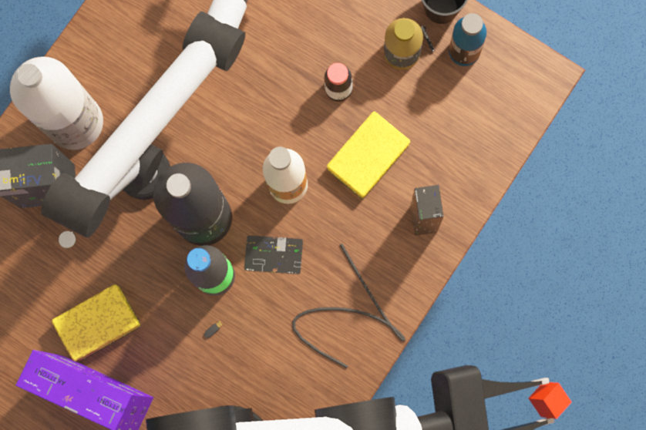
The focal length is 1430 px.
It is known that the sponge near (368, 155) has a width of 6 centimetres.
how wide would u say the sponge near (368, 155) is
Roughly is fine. 6 centimetres
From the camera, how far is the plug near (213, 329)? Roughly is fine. 171 centimetres
